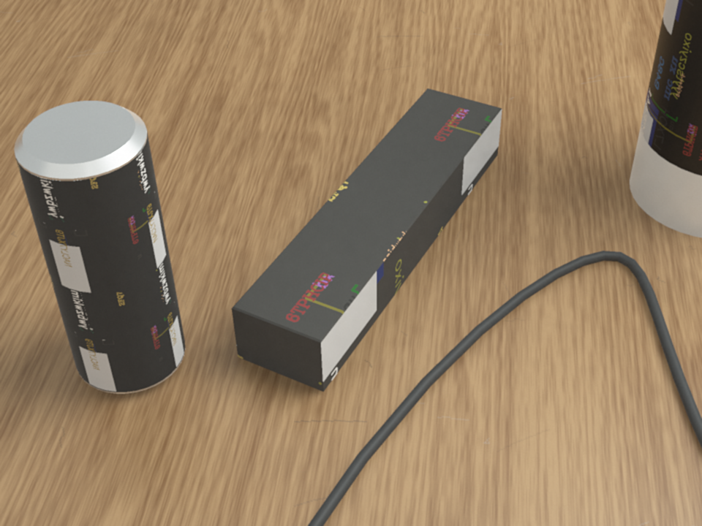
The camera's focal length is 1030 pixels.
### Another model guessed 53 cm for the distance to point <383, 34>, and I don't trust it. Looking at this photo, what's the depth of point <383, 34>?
Roughly 73.6 cm.

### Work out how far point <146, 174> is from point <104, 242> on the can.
Roughly 3.3 cm.

